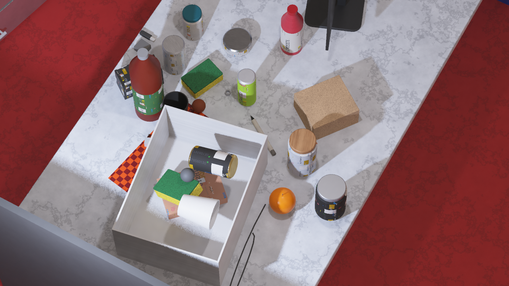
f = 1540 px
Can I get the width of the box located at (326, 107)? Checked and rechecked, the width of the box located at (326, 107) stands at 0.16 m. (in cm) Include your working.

Actual span ≈ 16.0 cm, as given
So the width is 16.0 cm.
